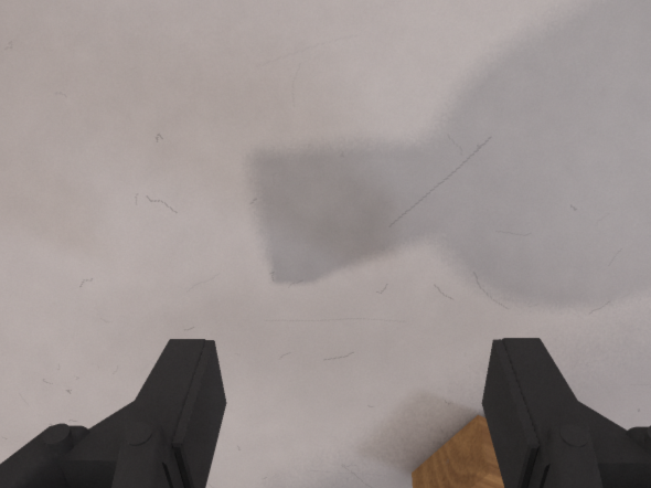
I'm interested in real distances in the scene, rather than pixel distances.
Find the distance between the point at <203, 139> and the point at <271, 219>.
2.7 centimetres
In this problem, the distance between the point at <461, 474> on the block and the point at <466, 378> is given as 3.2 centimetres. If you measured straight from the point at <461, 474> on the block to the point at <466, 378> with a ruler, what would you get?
3.2 centimetres
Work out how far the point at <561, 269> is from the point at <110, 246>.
12.8 centimetres
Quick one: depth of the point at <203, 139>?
13.4 centimetres
